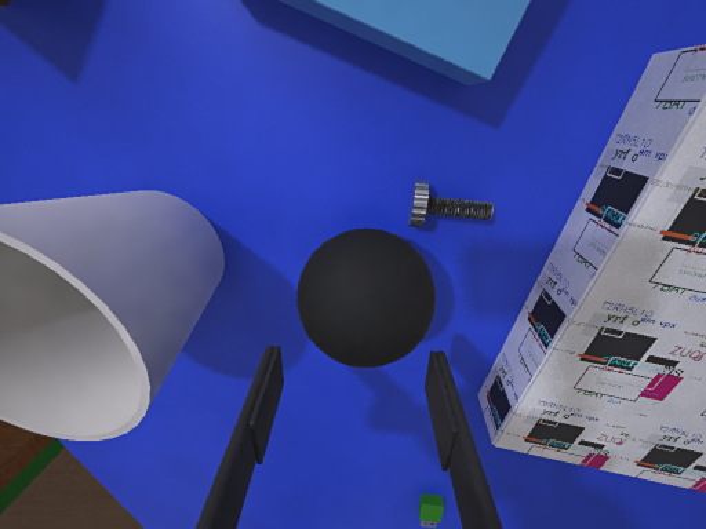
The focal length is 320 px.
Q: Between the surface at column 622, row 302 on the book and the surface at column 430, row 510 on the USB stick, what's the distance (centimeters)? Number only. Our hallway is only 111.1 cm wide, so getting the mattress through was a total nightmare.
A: 21
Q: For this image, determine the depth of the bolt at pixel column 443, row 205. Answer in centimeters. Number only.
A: 12.8
